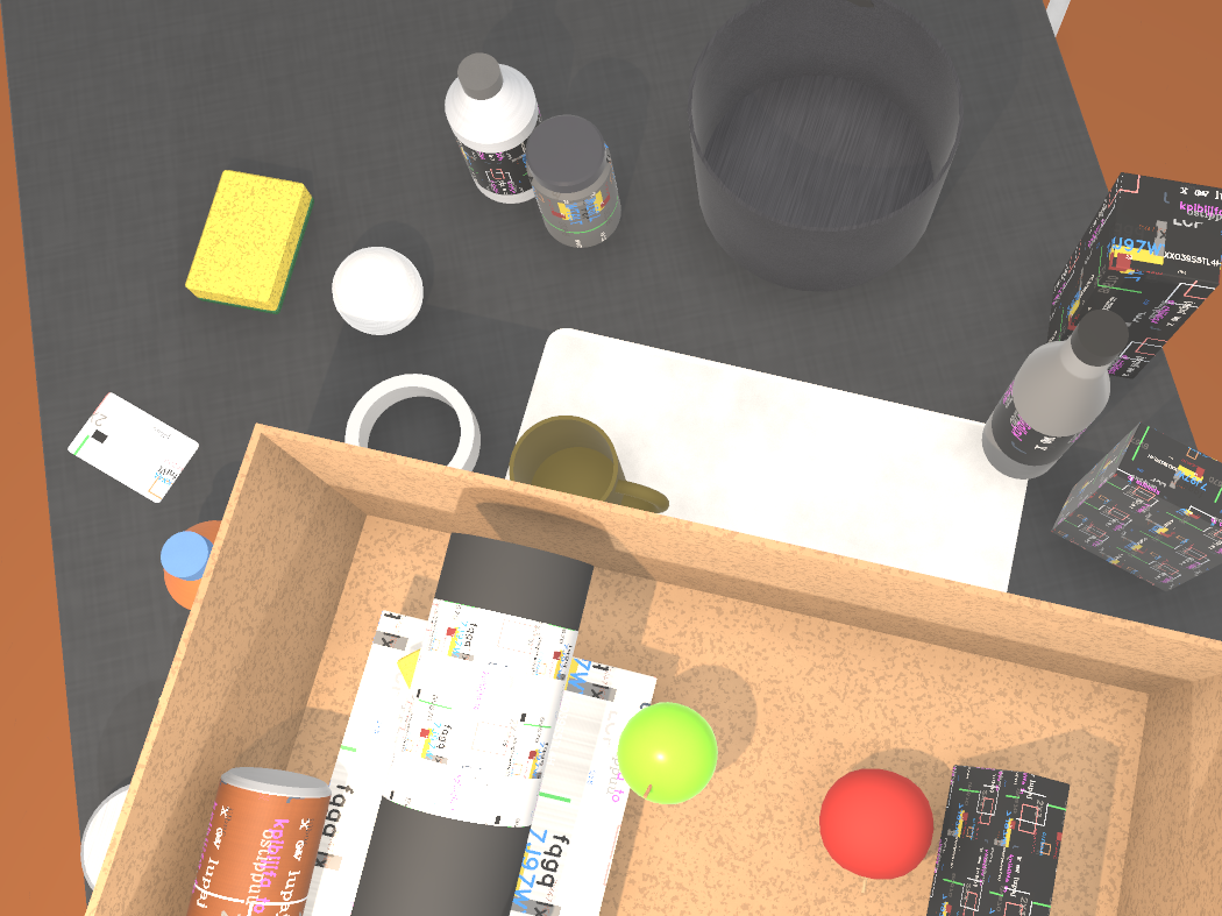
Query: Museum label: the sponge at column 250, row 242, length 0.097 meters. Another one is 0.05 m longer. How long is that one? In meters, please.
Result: 0.147 m
